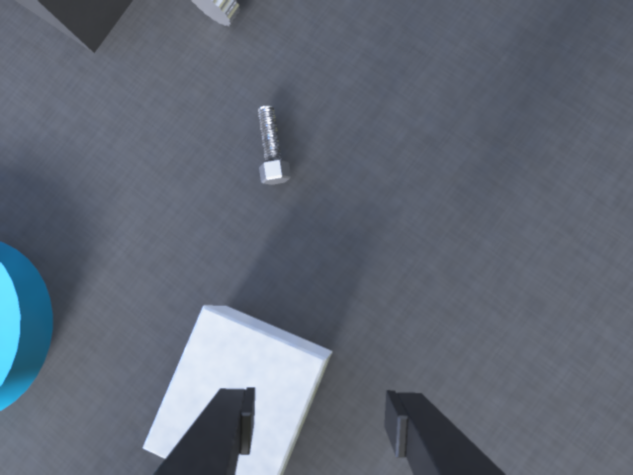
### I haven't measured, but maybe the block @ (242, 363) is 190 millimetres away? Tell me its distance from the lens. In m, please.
0.163 metres

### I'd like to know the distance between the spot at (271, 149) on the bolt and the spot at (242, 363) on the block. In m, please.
0.075 metres

